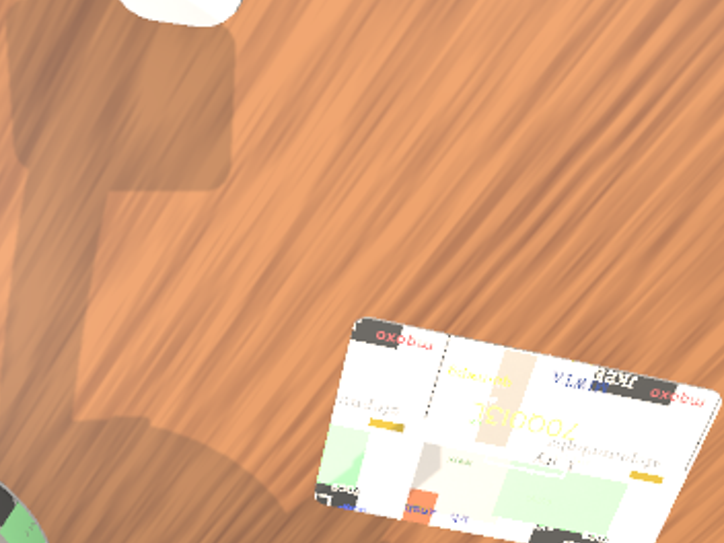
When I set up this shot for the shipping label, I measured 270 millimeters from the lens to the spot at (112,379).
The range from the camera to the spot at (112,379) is 270 millimeters.
